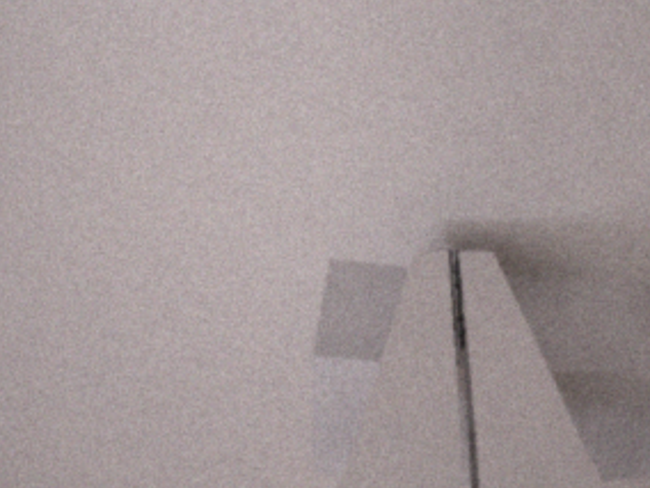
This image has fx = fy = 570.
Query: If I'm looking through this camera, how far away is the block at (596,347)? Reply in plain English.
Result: The range from the camera to the block at (596,347) is 0.115 m.
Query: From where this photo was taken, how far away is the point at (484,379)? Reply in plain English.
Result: In camera coordinates, the point at (484,379) has a depth of 0.086 m.
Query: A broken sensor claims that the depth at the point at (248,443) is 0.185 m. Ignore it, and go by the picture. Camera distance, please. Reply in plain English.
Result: Relative to the camera, the point at (248,443) sits at a depth of 0.2 m.
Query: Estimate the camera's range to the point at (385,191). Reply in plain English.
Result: The distance between the lens and the point at (385,191) is 0.122 m.
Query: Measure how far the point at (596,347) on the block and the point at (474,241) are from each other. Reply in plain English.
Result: A straight line from the point at (596,347) on the block to the point at (474,241) would be 0.037 m long.
